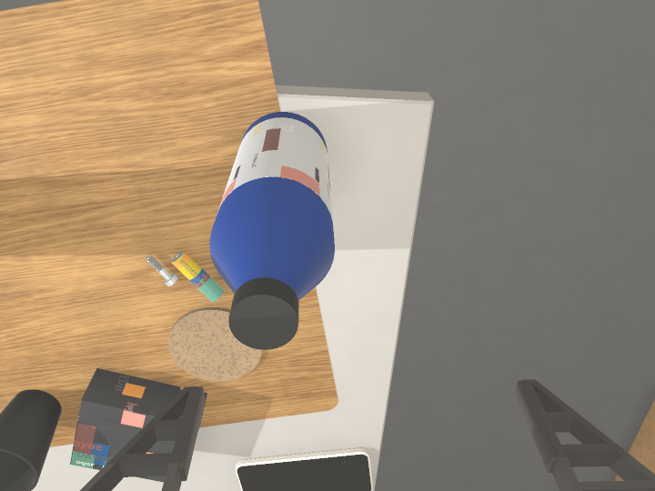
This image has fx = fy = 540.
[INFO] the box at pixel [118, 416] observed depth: 485 mm
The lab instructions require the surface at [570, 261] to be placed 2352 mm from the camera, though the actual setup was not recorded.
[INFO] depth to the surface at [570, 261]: 1222 mm
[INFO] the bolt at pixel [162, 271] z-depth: 449 mm
